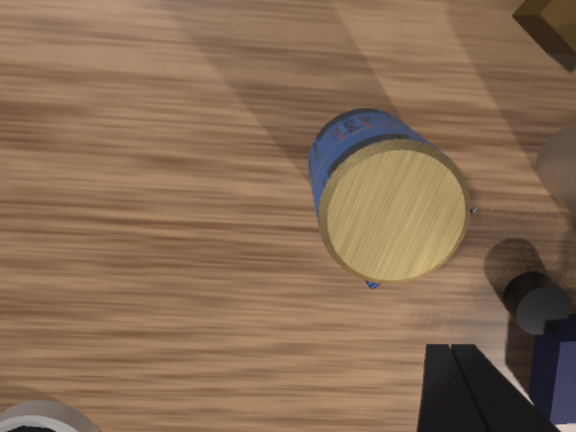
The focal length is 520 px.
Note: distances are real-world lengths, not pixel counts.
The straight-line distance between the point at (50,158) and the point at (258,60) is 151mm.
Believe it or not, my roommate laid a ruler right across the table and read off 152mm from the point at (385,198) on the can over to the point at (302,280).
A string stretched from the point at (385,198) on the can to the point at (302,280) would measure 152mm.
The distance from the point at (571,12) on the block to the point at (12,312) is 416mm.
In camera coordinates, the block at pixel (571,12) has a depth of 281mm.
